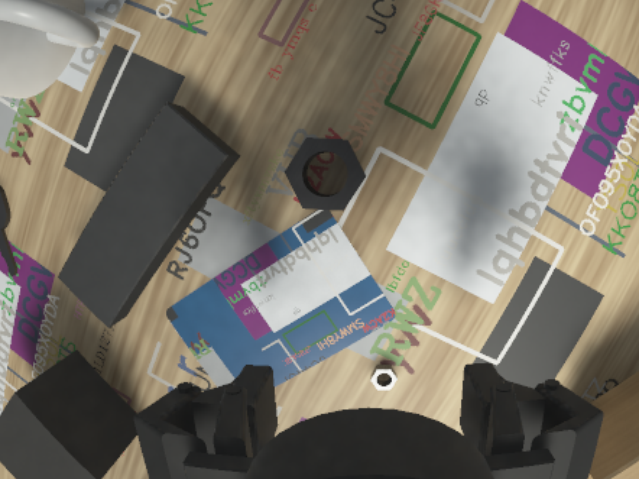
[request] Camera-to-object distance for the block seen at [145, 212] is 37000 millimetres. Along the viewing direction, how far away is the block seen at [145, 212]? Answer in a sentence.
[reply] I think there's been a mix-up: it looks like 165 millimetres, not 37000 millimetres.
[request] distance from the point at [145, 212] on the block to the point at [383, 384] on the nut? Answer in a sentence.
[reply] I get 119 millimetres.
